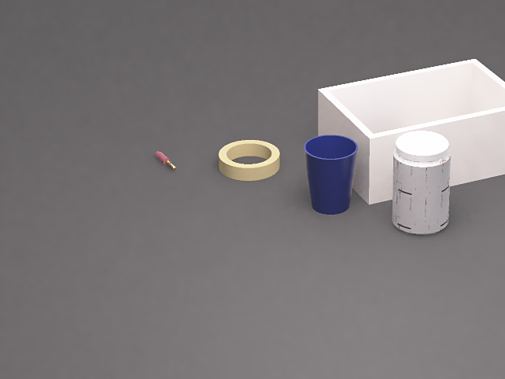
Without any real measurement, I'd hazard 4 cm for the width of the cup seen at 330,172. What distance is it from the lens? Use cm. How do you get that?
Real size ~ 7.2 cm
Edge pixels: (307, 174), (353, 174)
Size in pixels = 353 - 307 = 46 px
Focal length ~ 1800 px
Distance from the camera = focal length * real size / size in pixels = 1800 * 7.2 / 46 = 281.7 cm
